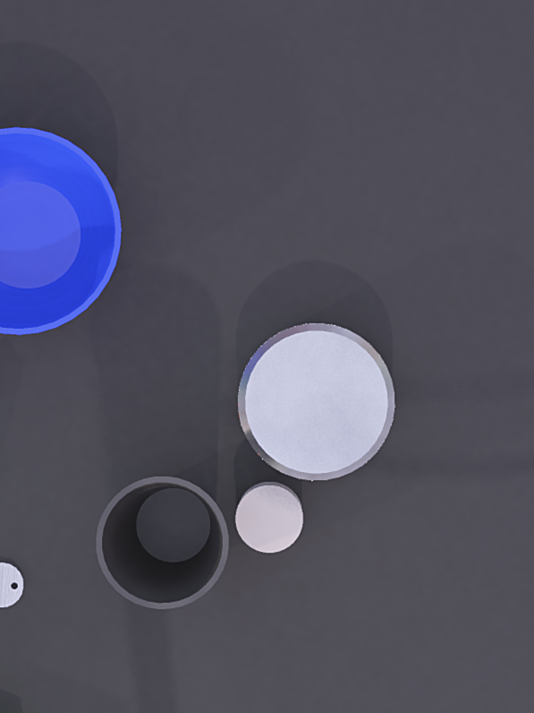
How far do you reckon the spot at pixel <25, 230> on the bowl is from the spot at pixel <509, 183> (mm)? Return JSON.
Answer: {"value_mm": 270}
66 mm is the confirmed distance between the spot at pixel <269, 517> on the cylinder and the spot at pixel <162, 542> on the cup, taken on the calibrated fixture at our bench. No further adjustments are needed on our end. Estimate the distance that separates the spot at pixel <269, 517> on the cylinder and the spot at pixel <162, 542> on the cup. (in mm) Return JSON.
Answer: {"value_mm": 66}
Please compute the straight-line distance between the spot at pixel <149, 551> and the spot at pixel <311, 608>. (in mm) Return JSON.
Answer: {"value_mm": 96}
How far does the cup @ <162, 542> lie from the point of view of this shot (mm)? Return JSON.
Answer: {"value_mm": 1084}
